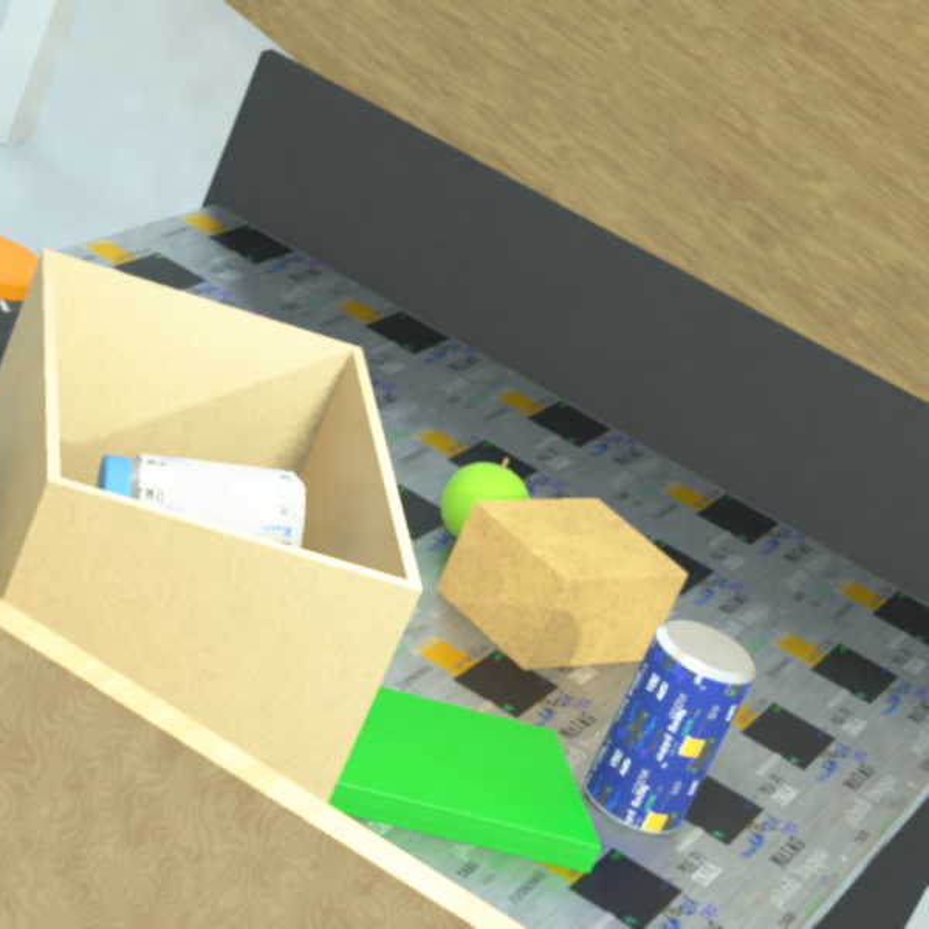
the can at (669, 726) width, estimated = 0.06 m.
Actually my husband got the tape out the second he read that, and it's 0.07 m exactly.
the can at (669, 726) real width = 0.07 m.
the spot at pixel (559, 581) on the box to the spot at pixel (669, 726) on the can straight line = 0.2 m.
